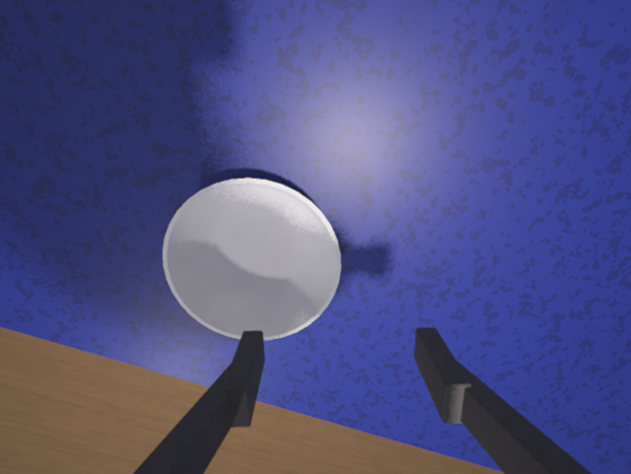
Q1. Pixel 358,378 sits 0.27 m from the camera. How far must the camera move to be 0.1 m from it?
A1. 0.17 m

